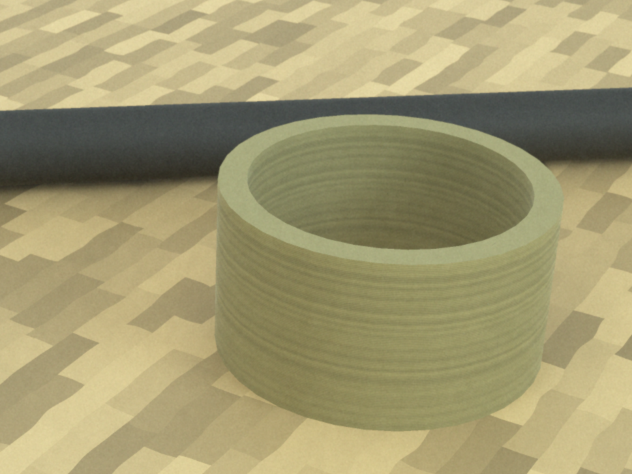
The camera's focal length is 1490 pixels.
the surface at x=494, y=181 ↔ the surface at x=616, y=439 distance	8.2 cm.
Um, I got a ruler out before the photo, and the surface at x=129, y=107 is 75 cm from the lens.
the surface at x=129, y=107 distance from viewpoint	75 cm.
